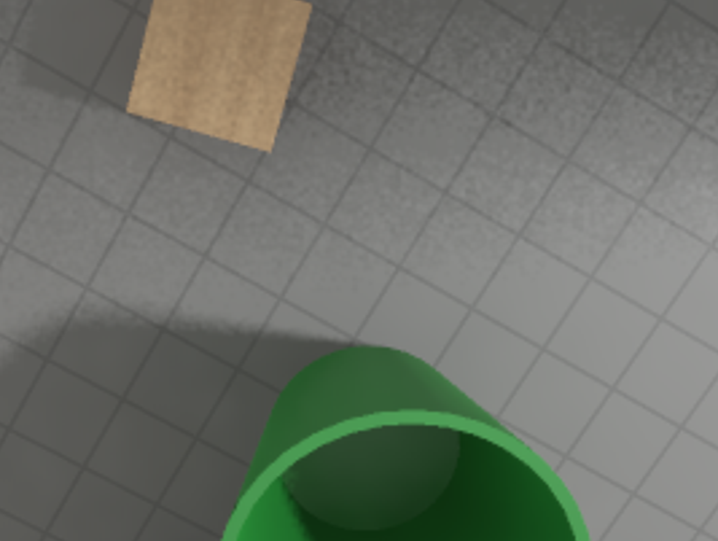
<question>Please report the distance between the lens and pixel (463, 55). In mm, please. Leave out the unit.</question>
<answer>307</answer>
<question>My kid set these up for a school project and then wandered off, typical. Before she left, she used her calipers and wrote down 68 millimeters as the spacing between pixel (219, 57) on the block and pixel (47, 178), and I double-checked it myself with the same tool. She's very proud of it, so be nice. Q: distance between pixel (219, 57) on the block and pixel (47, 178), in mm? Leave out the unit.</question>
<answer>68</answer>
